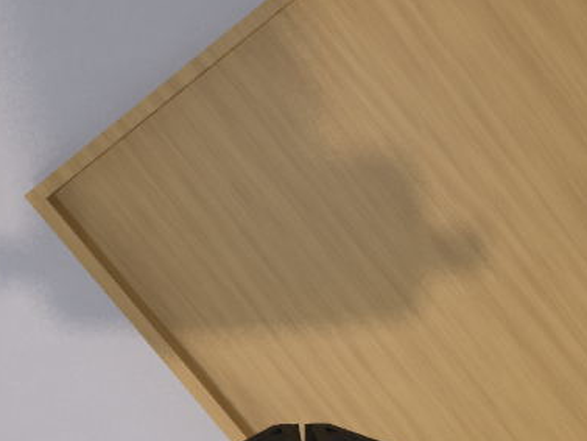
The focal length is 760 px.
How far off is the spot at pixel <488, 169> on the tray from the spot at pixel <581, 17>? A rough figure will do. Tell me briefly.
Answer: About 0.05 m, straight-line.
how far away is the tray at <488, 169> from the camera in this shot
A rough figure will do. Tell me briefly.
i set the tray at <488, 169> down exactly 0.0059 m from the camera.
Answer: It looks closer to 0.21 m, so I'd double-check that 0.0059 m.
